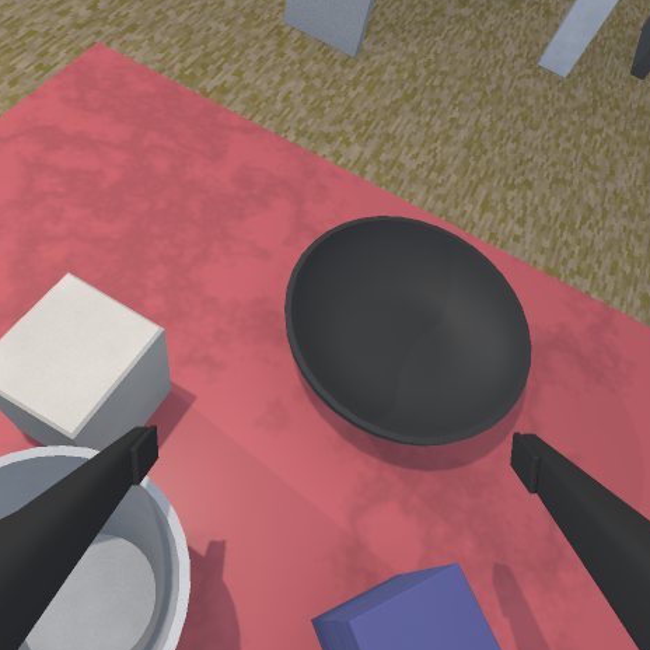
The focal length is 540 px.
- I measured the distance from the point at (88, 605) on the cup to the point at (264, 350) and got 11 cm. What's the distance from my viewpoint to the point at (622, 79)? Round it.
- 144 cm.
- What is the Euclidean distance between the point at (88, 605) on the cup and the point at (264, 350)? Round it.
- 11 cm.
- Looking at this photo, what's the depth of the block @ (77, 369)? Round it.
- 15 cm.
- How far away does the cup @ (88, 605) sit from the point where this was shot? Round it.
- 17 cm.
